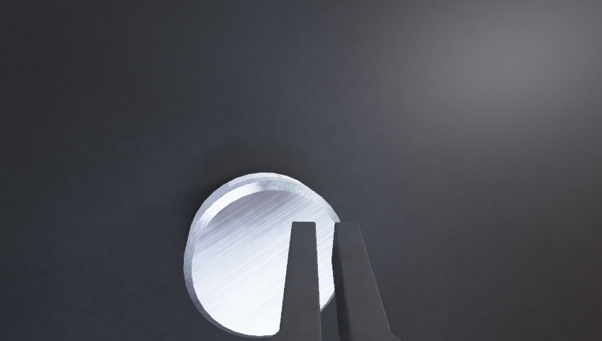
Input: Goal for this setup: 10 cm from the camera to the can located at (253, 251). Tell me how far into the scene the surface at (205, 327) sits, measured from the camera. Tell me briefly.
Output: The z-distance from the camera to the surface at (205, 327) is 20.1 cm.
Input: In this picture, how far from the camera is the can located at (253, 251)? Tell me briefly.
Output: Along the camera's viewing axis, the can located at (253, 251) is 16.5 cm out.
